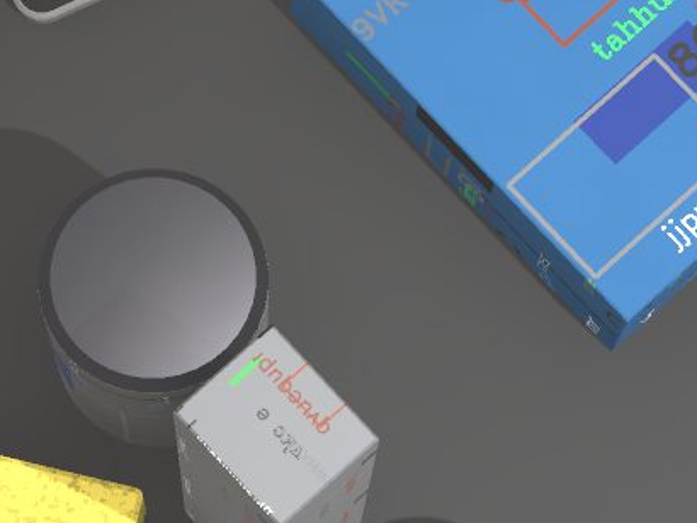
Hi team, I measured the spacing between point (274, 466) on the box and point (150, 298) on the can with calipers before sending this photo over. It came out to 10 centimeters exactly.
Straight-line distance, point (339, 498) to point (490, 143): 15 centimeters.
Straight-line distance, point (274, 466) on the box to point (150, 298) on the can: 10 centimeters.
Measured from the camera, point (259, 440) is 83.5 centimeters away.
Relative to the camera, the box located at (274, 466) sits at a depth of 83.3 centimeters.
